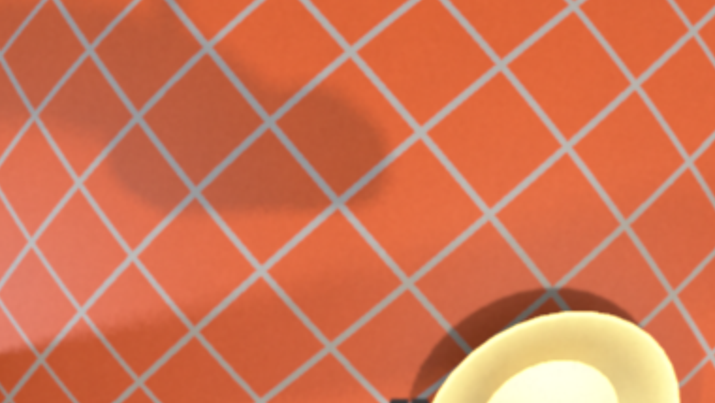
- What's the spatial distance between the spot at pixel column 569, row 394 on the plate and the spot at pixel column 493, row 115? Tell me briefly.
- ~174 mm
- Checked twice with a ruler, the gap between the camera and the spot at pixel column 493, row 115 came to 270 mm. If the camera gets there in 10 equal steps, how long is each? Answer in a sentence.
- Going by the figure you gave, it's 27 mm.
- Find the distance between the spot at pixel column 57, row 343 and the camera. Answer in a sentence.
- That's 301 mm.
